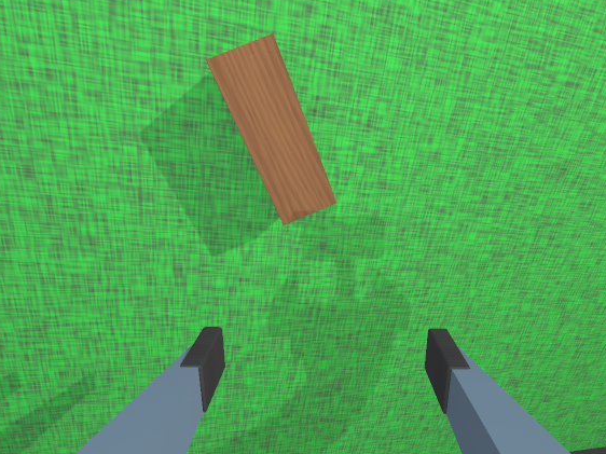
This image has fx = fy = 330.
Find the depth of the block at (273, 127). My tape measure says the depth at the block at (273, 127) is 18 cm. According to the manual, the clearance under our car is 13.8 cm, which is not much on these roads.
18 cm

